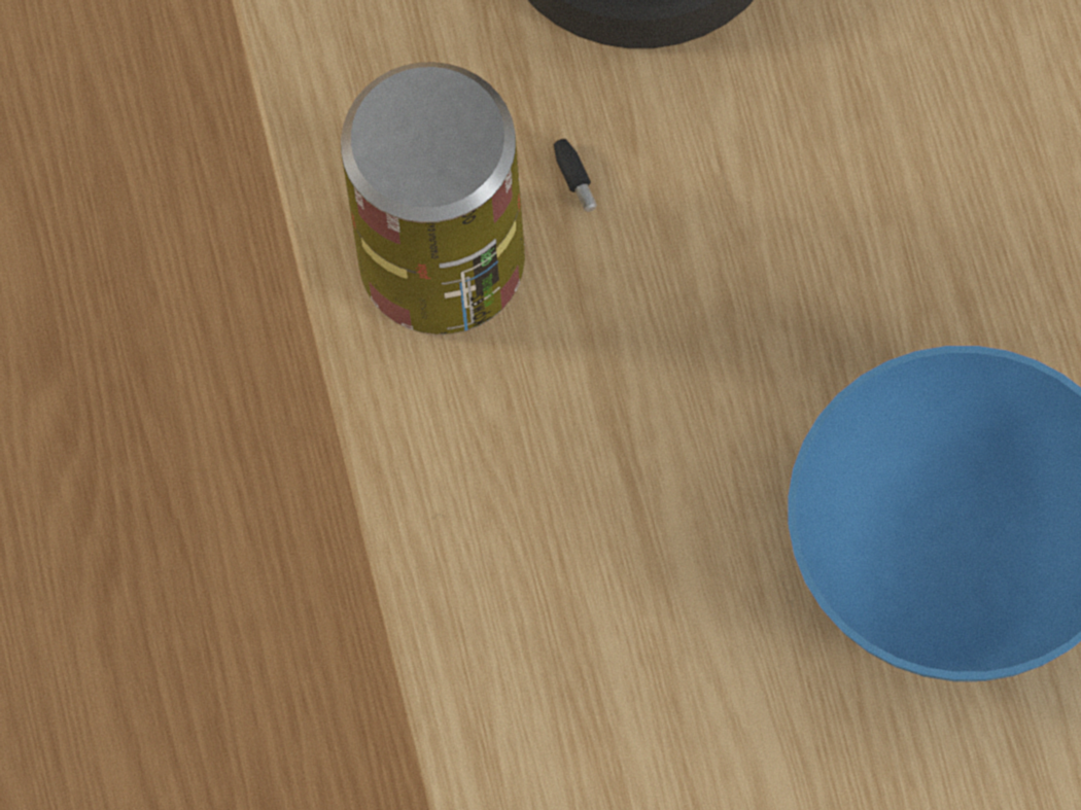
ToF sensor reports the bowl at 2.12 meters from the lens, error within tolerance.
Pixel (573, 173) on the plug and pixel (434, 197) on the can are 0.14 meters apart.
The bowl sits 2.12 meters from the camera.
